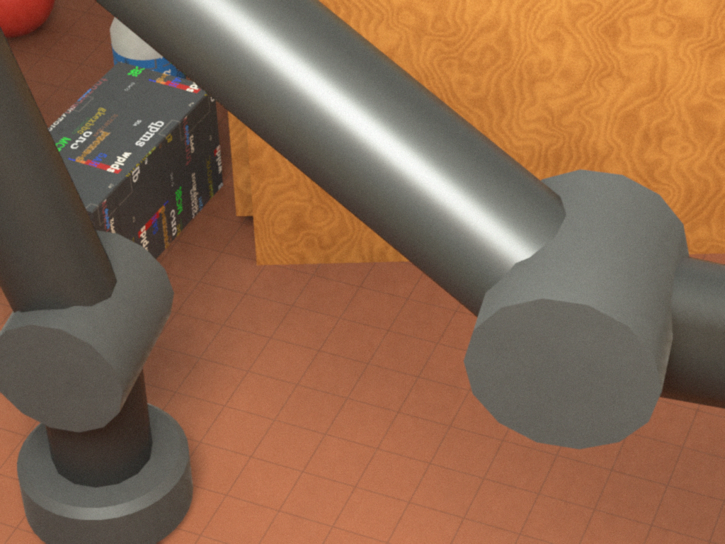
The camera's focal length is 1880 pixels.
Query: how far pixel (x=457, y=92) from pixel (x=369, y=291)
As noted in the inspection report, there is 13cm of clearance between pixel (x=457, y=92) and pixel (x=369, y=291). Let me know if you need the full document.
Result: 13cm.
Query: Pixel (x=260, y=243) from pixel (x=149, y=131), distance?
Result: Approx. 9cm.
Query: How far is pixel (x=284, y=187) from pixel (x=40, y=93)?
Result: Approx. 25.4cm.
